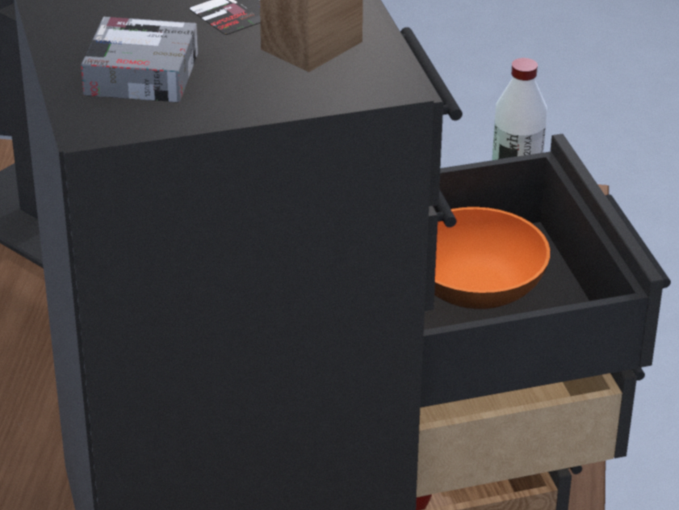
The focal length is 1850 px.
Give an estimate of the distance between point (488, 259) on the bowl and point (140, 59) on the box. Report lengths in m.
0.5 metres
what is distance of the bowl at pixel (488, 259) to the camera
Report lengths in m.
1.78 metres
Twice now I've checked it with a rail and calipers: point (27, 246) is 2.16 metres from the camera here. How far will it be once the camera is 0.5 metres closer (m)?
1.66 metres
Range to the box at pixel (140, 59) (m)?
1.41 metres
